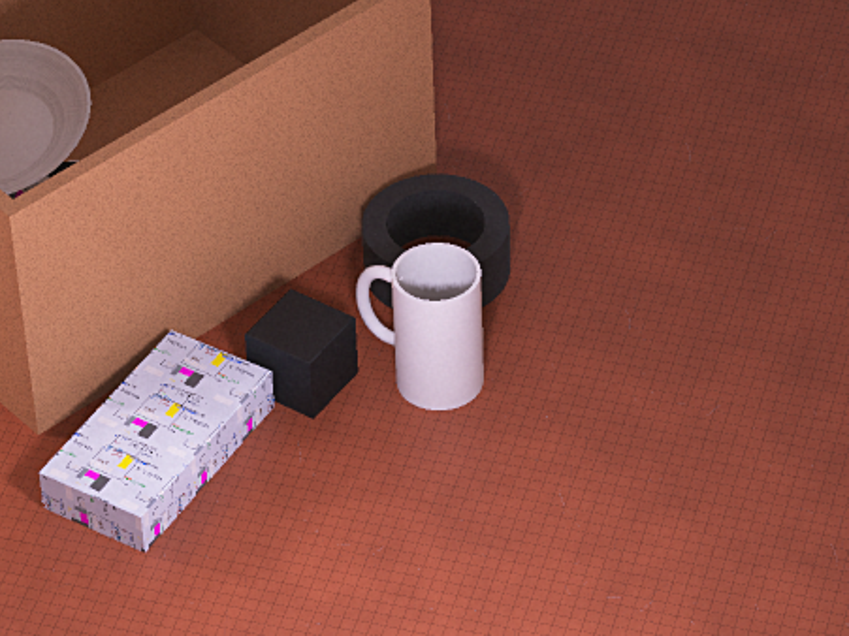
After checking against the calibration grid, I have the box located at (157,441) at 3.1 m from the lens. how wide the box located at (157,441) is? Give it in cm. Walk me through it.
Distance from the camera ≈ 310.0 cm (as stated)
Endpoints: (110, 398), (206, 482)
Apparent size = √((206 − 110)² + (482 − 398)²) = 128 px
Focal length ≈ 3970 px
Physical size = distance from the camera × apparent size / focal length = 310.0 × 128 / 3970 = 10.0 cm
